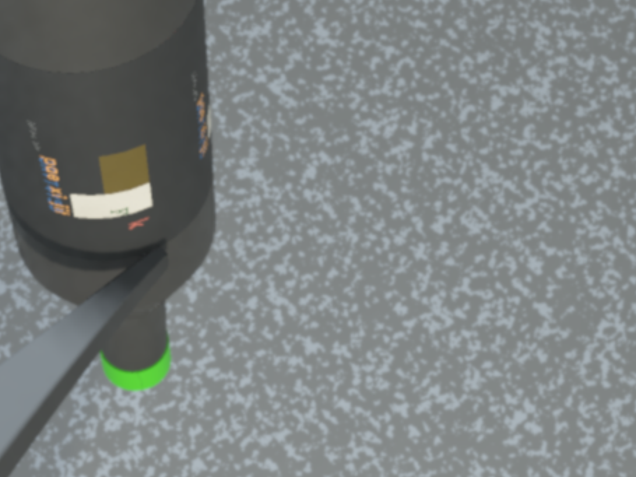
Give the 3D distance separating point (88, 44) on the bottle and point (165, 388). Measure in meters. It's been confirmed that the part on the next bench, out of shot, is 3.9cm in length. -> The distance is about 1.112m.
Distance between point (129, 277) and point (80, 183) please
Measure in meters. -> roughly 0.047m
